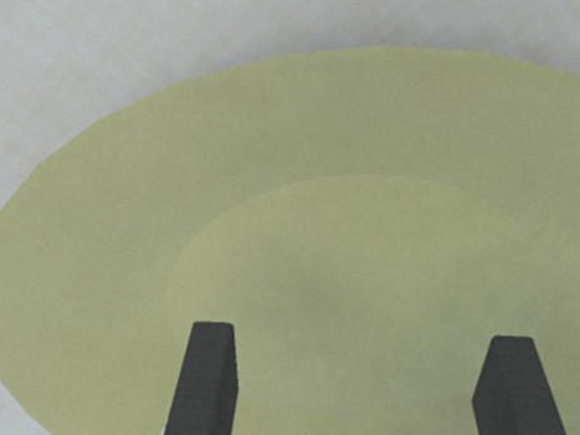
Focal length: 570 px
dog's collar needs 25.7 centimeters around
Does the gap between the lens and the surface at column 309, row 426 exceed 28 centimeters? No
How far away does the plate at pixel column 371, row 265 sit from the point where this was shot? That's 16.2 centimeters.
